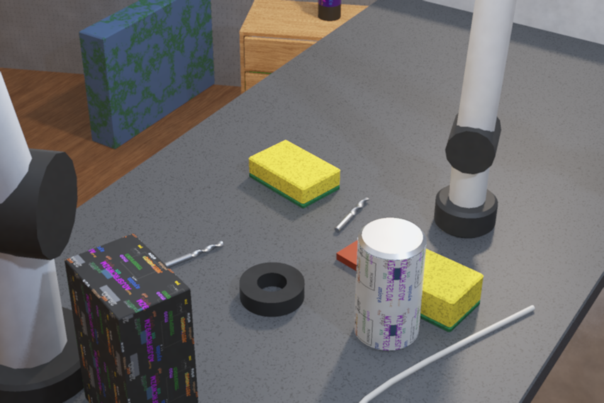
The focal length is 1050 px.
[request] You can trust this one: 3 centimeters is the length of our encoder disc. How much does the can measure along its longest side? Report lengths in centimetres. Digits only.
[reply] 13.3
